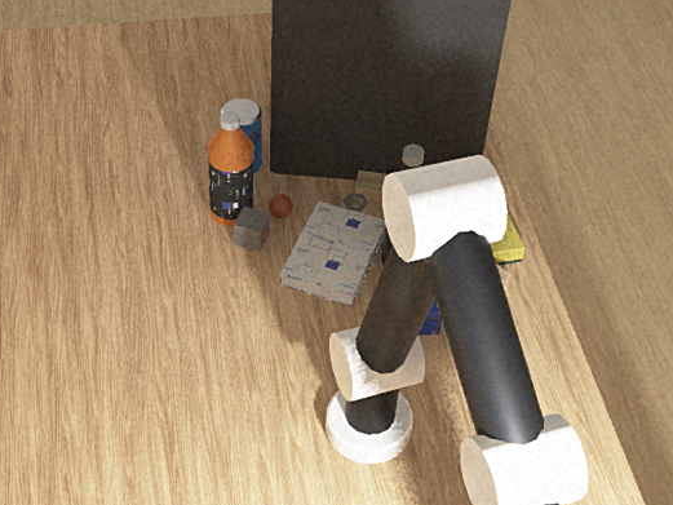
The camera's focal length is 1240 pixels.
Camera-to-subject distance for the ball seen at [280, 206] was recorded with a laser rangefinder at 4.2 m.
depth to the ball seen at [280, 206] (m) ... 4.2
